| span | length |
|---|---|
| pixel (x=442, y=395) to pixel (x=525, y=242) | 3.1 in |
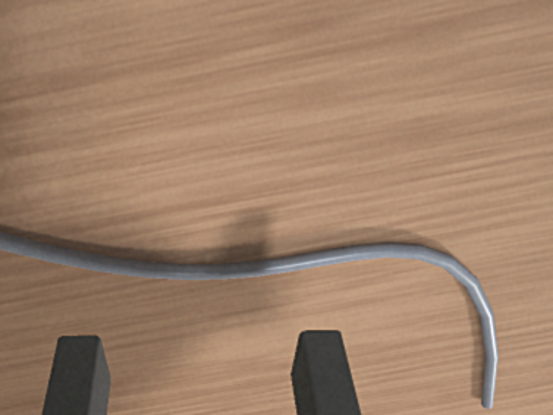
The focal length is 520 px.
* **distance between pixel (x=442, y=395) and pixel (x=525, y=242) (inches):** 3.1
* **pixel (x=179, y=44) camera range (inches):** 3.9
